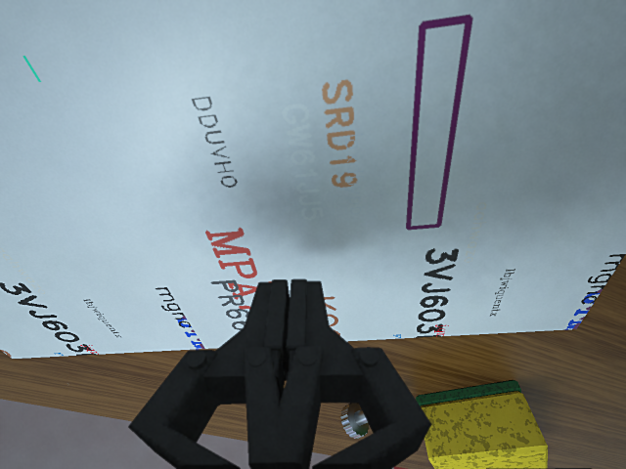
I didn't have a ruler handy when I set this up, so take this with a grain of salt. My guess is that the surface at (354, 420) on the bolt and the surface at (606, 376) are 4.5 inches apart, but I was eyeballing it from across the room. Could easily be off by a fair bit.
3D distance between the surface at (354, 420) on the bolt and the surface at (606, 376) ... 5.7 inches
